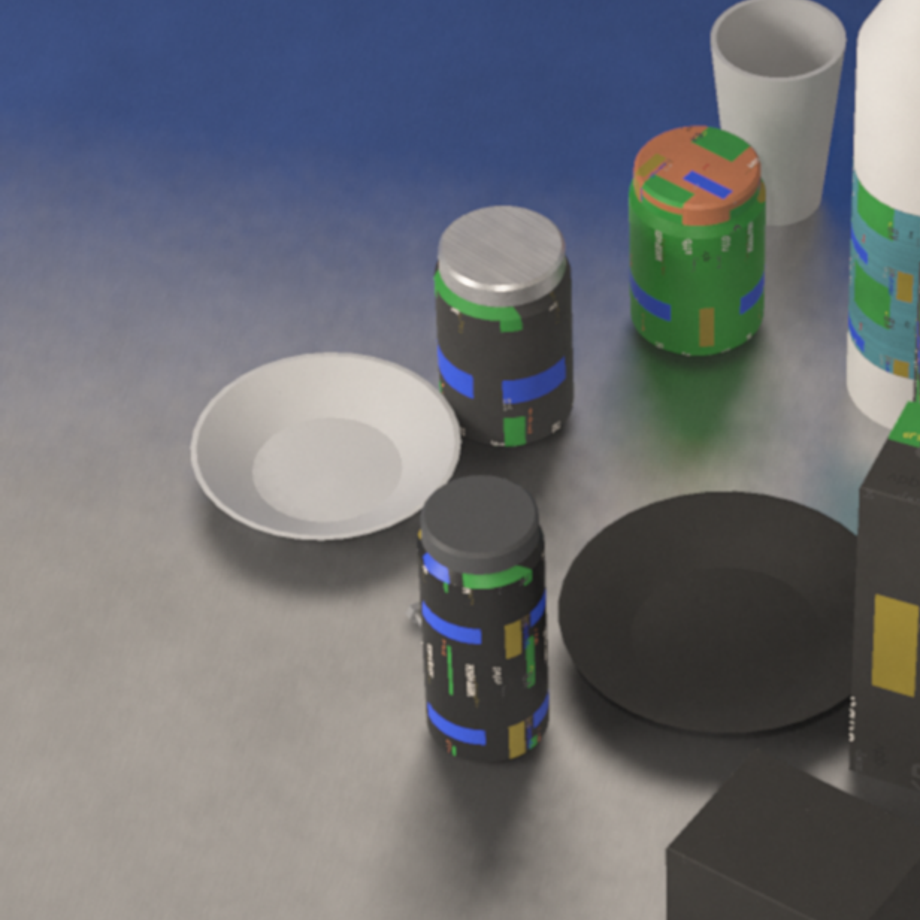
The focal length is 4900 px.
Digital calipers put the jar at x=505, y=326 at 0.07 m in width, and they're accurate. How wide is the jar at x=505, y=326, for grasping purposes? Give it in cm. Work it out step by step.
True size ≈ 7.0 cm (given)
No estimate is needed, so the answer is 7.0 cm.
